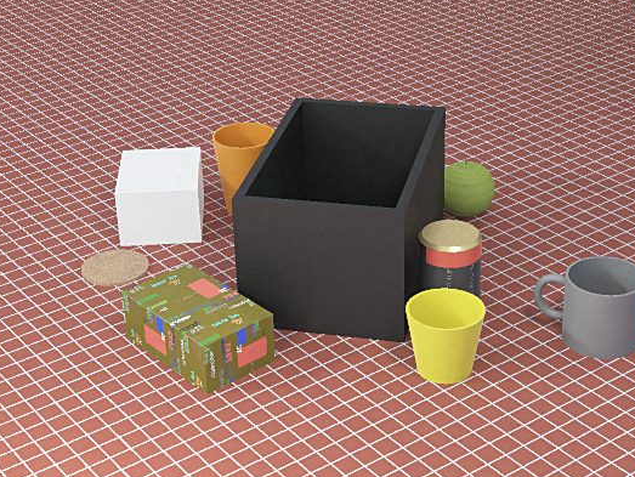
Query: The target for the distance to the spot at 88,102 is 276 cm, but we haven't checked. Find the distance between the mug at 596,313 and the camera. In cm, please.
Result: 154
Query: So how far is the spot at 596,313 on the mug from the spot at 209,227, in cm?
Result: 57
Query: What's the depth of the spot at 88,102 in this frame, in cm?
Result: 226
